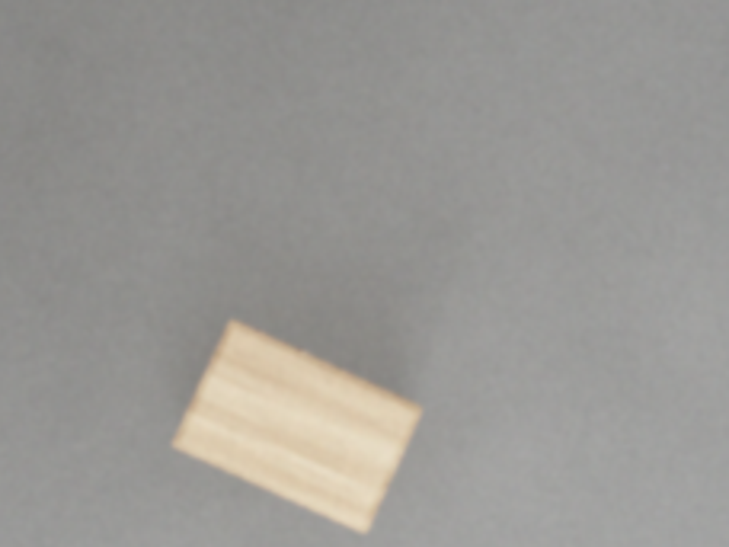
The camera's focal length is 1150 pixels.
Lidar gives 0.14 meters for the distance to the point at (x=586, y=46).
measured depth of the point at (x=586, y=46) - 0.14 meters
